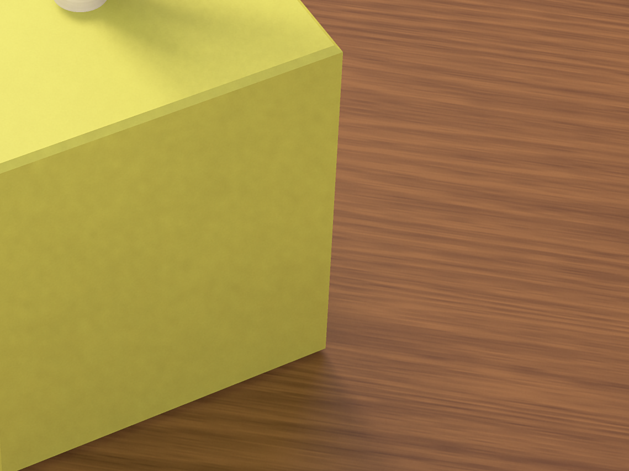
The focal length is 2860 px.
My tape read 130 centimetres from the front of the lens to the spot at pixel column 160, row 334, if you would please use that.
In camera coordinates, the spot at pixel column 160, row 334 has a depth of 130 centimetres.
